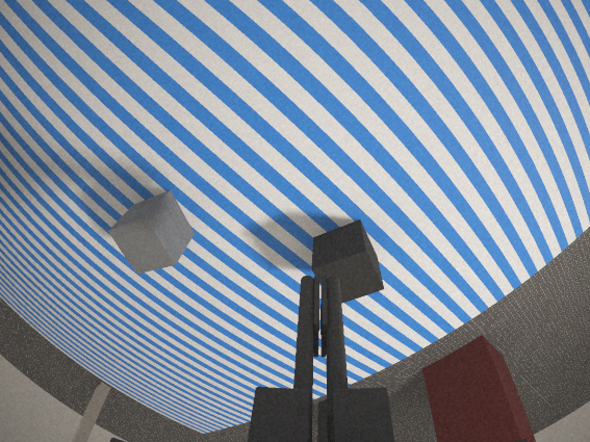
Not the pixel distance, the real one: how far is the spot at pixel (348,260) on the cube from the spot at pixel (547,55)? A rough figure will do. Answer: Around 21 cm
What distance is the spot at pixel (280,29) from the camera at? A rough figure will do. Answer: Around 16 cm
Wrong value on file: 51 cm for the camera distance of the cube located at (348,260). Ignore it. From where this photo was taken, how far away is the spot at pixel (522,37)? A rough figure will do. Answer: Around 14 cm
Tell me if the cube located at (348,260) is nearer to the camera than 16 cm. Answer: Nope
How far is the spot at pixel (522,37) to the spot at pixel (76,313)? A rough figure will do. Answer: Around 56 cm
